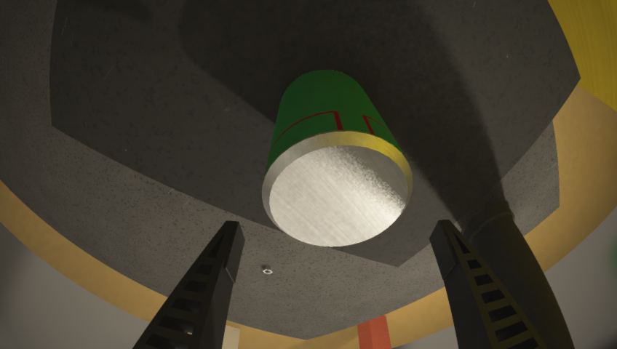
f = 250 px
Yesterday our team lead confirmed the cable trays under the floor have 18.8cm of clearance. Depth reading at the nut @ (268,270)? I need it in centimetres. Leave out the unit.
34.3

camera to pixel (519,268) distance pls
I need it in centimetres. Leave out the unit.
20.6

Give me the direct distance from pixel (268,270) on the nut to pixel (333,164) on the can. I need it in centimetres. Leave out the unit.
29.3

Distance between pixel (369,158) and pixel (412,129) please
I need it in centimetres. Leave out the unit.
13.8

